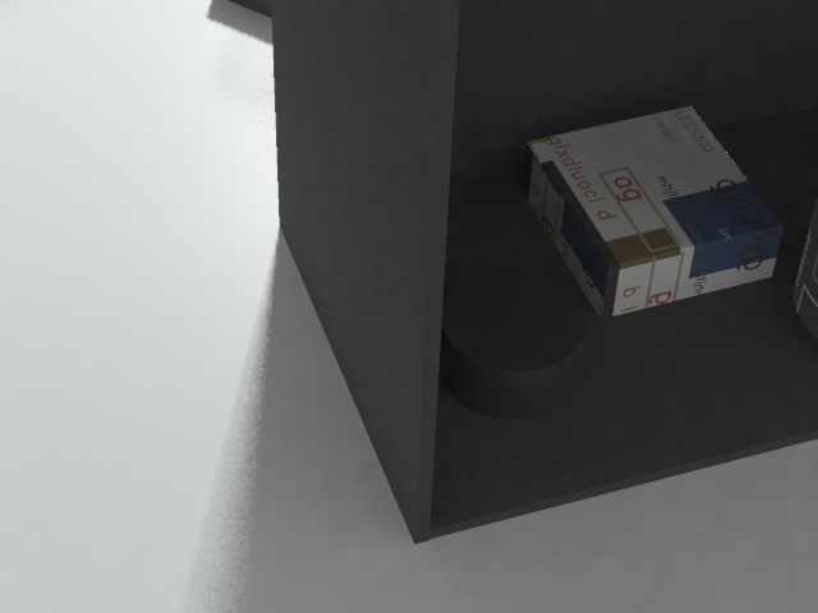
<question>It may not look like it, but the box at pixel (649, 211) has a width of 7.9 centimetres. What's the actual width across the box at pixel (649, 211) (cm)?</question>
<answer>7.9 cm</answer>
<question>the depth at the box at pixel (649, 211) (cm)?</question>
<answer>64.4 cm</answer>
